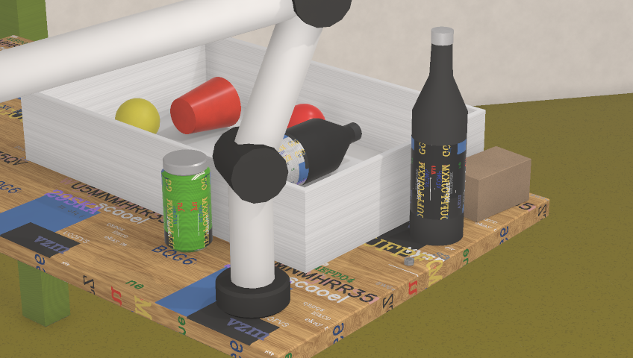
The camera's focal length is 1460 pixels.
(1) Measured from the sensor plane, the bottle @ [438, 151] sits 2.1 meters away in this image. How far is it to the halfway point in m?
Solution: It works out to 1.05 meters.
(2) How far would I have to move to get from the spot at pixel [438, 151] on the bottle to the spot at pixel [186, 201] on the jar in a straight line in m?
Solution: Straight line: 0.37 meters.
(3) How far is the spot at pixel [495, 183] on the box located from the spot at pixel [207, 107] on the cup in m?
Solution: 0.55 meters
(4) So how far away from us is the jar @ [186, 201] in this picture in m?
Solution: 2.1 meters.
